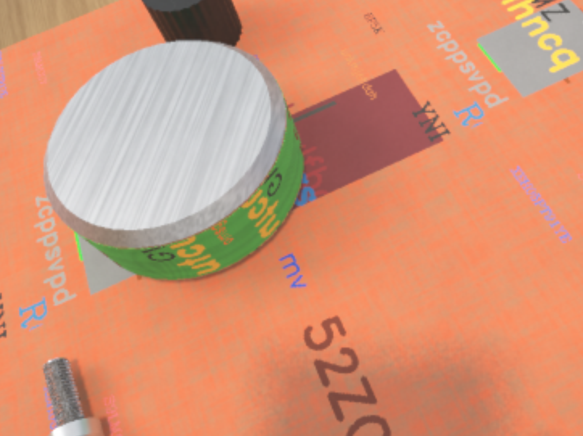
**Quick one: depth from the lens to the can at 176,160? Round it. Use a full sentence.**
The depth of the can at 176,160 is 18 cm.

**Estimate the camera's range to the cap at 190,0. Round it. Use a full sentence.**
Relative to the camera, the cap at 190,0 sits at a depth of 23 cm.

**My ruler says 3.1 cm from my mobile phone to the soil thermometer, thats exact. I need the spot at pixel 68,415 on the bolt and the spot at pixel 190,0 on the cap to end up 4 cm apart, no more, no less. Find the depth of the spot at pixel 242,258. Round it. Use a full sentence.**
The distance between the lens and the spot at pixel 242,258 is 19 cm.

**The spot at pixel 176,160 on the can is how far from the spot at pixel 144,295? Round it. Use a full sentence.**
In the real scene, the spot at pixel 176,160 on the can and the spot at pixel 144,295 are separated by 5 cm, point to point.

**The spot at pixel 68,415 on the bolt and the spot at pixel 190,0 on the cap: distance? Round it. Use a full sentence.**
Between the spot at pixel 68,415 on the bolt and the spot at pixel 190,0 on the cap, the distance is 16 cm.

